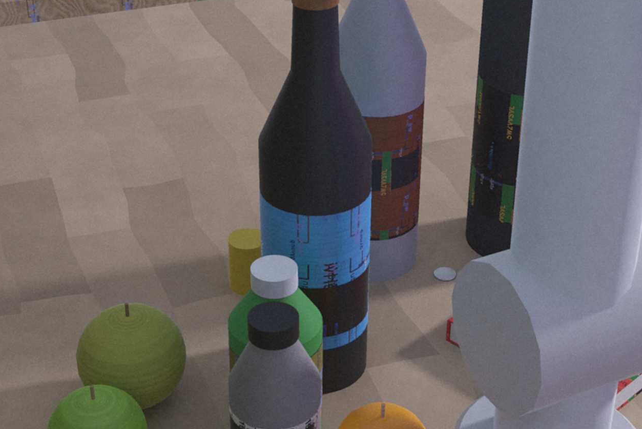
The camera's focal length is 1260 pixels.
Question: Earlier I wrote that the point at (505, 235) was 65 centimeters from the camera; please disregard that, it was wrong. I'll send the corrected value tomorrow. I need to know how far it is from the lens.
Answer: 103 centimeters

